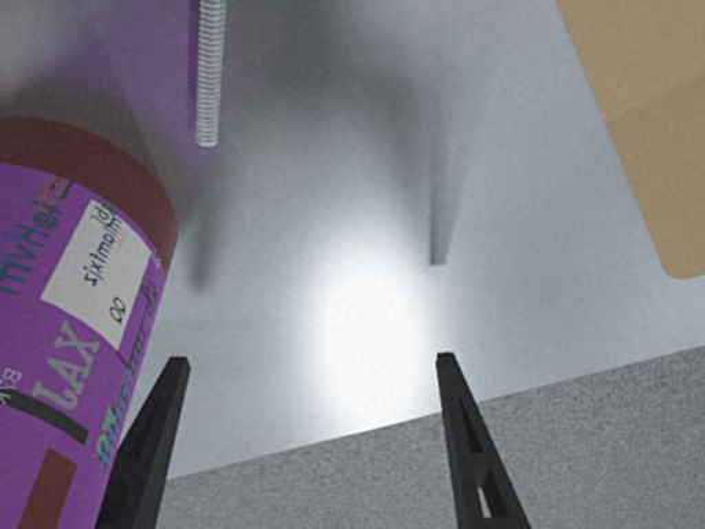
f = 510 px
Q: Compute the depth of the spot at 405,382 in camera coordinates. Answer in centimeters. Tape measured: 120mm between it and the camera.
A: 12 cm.
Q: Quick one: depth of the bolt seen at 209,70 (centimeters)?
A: Approx. 6.1 cm.
